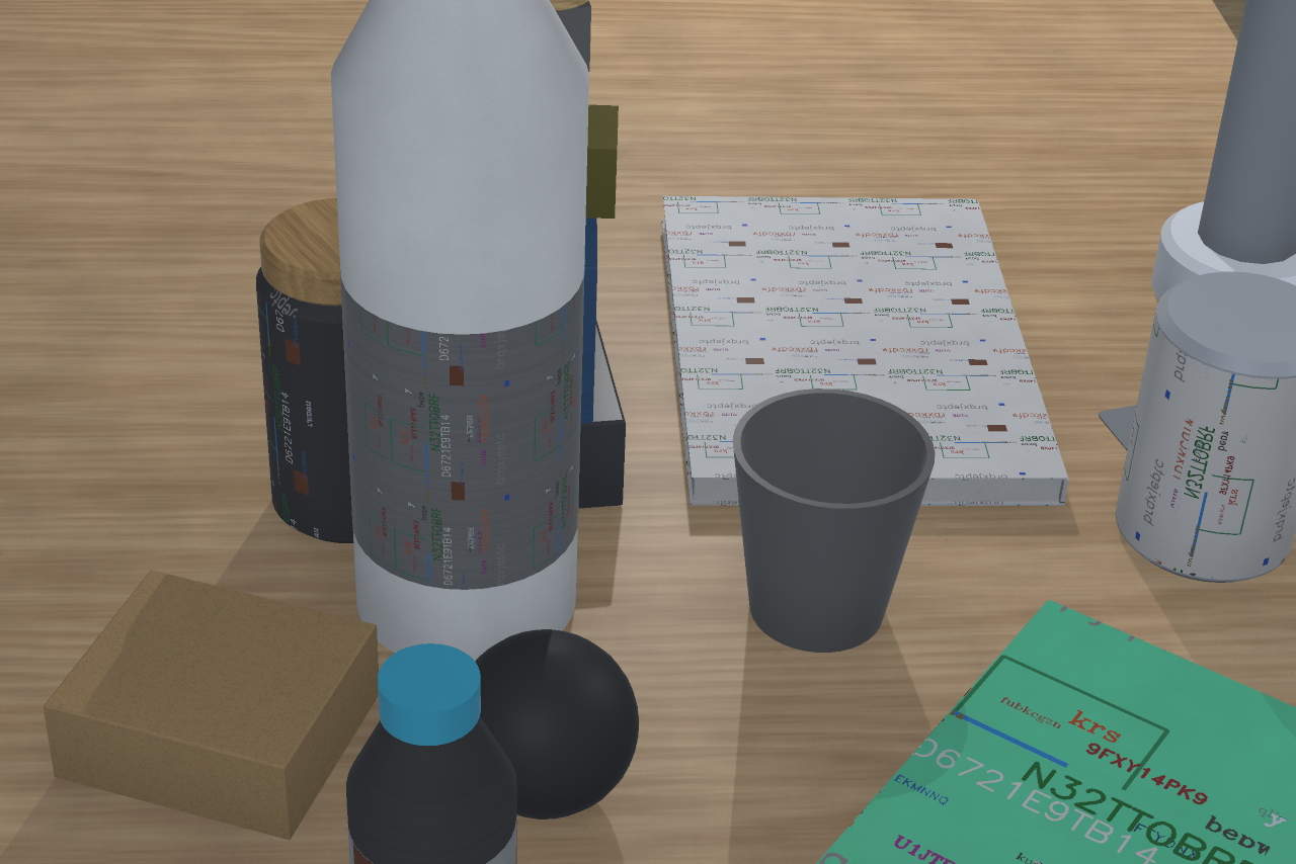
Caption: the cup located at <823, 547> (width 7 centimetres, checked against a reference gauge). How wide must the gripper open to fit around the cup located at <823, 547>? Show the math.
True size = 7.0 cm (given)
Answer: 7.0 cm
